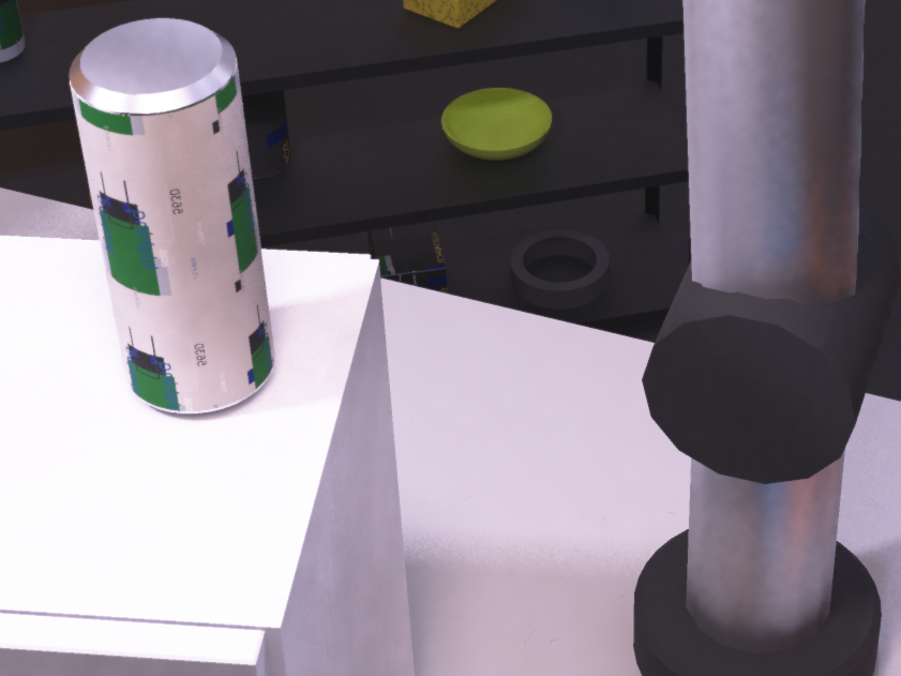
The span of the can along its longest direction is 13.9cm.
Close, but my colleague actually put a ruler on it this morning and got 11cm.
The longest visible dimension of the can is 11cm.
